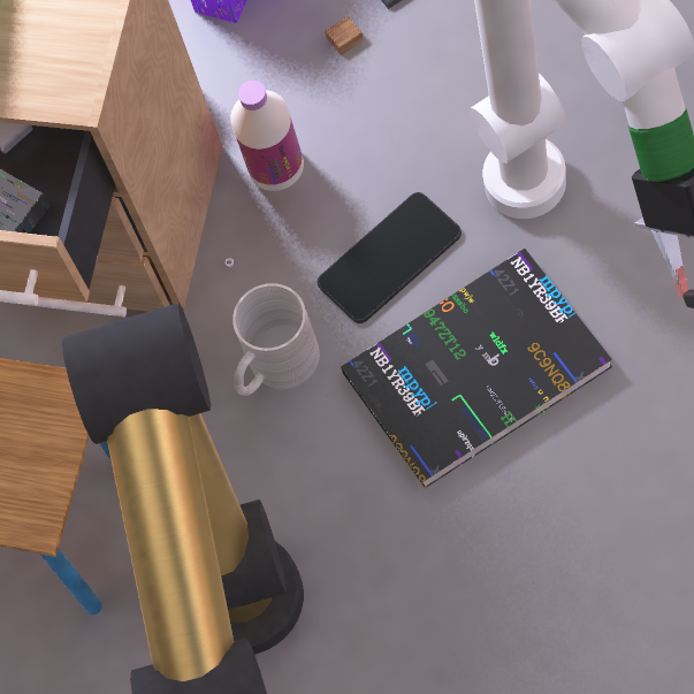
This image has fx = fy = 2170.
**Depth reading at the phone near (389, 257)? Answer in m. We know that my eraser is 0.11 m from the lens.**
approximately 2.44 m

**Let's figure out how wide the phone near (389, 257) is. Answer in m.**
approximately 0.07 m

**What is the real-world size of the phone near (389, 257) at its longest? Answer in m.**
approximately 0.16 m

